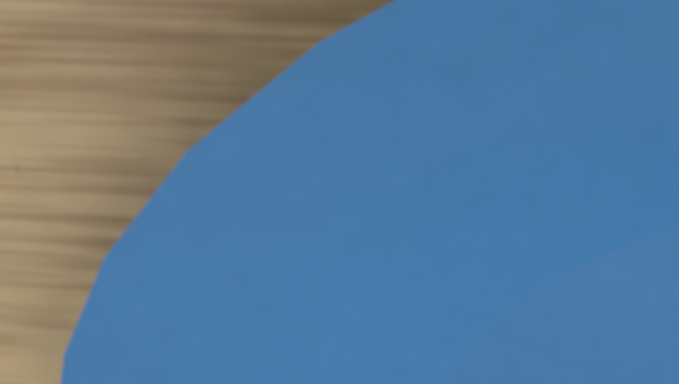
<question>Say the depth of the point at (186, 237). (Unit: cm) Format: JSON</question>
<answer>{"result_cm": 12.6}</answer>
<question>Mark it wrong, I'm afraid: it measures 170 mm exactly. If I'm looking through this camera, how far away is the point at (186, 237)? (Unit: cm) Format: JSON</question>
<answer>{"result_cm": 17}</answer>
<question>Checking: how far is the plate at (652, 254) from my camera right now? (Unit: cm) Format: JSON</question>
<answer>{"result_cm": 18.4}</answer>
